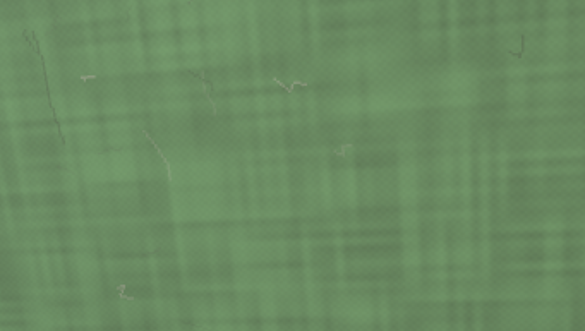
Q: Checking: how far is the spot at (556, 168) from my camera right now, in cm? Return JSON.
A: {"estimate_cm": 20.5}
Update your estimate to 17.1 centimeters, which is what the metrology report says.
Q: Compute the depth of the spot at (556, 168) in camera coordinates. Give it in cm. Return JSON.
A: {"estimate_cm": 17.1}
